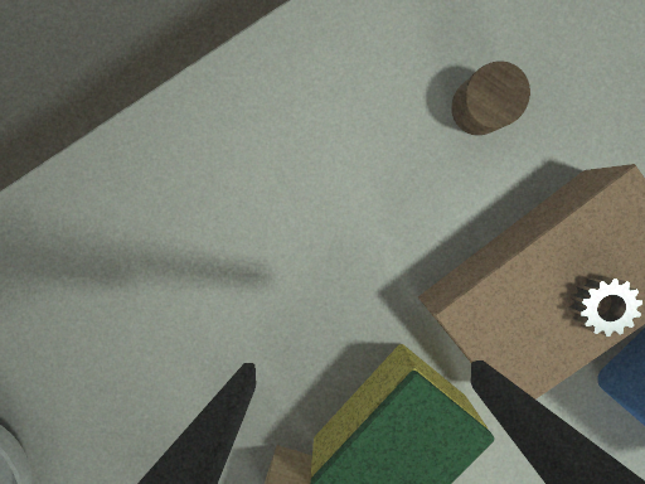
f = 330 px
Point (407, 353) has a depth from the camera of 0.2m.
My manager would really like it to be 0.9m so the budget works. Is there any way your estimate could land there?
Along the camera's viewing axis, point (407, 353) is 0.2m out.
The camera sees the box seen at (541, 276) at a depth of 0.17m.
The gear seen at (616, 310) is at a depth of 0.17m.
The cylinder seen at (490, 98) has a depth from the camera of 0.18m.
